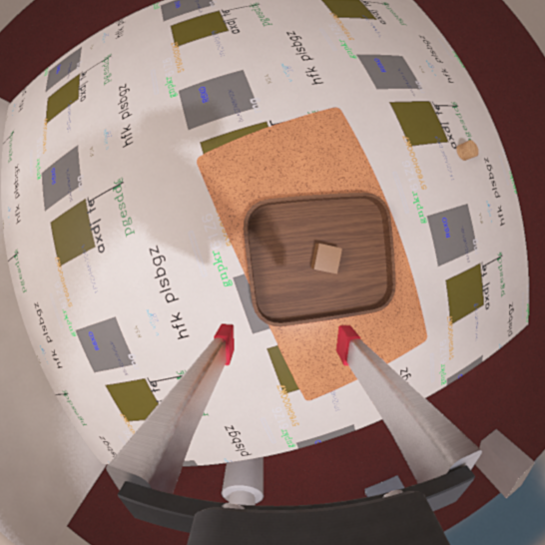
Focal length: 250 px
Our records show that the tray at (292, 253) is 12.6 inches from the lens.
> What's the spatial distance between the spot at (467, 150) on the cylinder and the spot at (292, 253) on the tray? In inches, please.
13.9 inches
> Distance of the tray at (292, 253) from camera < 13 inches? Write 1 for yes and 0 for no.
1
